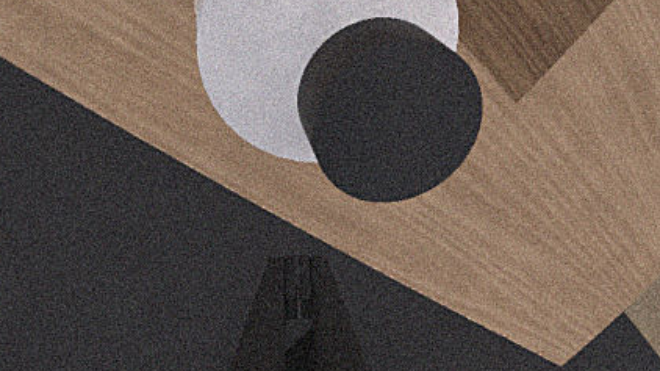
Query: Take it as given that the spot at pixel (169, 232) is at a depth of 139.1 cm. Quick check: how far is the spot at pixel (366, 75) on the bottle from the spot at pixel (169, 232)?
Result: 139.7 cm
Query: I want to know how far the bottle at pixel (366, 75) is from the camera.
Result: Depth: 7.7 cm.
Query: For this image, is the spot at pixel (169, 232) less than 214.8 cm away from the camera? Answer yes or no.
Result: yes
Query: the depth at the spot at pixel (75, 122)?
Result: The camera is 114.9 cm from the spot at pixel (75, 122).
